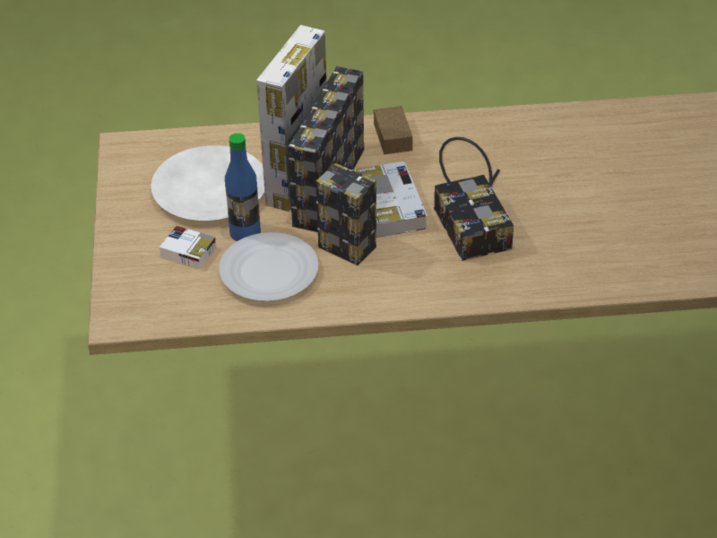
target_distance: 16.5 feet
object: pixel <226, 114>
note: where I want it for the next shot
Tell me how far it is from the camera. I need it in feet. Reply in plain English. That's 14.4 feet.
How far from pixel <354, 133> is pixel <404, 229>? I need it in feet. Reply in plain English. Somewhere around 0.8 feet.
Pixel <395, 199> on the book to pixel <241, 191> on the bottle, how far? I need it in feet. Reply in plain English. Around 1 foot.
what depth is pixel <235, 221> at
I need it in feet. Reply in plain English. Close to 9.3 feet.
